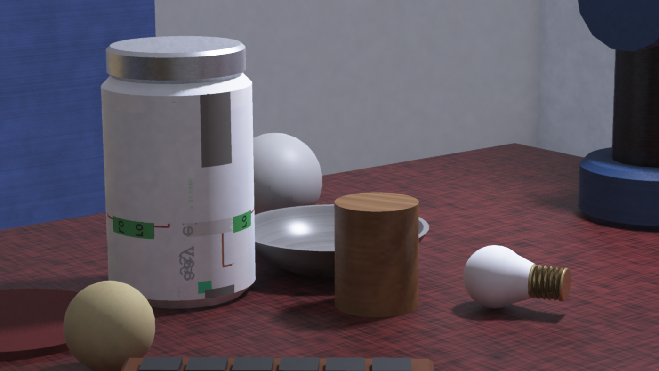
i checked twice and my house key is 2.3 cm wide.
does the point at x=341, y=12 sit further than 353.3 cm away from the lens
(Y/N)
Y
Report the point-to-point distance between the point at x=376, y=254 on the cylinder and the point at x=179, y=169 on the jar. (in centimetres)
10.4 cm
